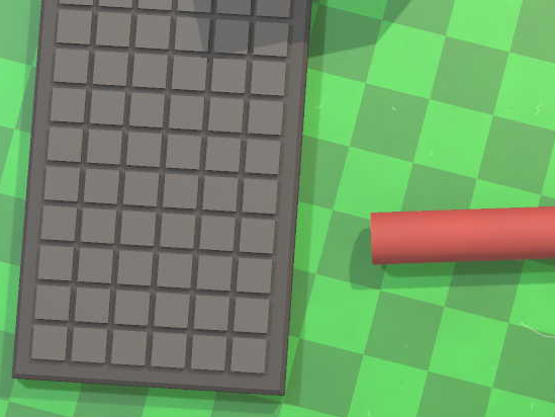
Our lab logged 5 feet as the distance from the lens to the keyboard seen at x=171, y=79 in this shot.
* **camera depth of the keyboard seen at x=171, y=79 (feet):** 5
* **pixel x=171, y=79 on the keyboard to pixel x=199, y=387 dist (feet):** 0.5
